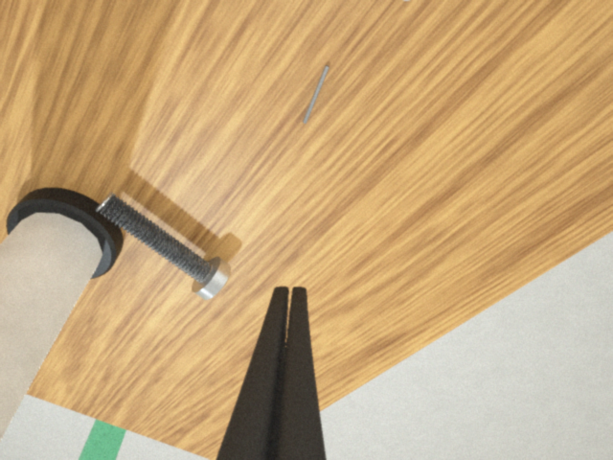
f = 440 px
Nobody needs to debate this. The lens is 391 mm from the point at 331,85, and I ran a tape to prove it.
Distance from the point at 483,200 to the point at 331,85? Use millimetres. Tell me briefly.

As the crow flies, the point at 331,85 to the point at 483,200 is 204 mm.

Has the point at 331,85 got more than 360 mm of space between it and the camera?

Yes.

